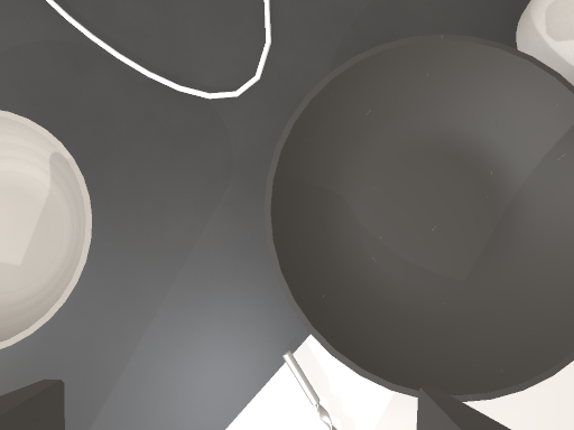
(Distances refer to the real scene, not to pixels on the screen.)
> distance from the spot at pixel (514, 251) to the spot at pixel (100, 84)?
~24.4 cm
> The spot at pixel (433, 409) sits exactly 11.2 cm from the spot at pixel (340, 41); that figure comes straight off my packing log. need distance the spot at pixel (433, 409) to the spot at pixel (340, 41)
I get 11.2 cm.
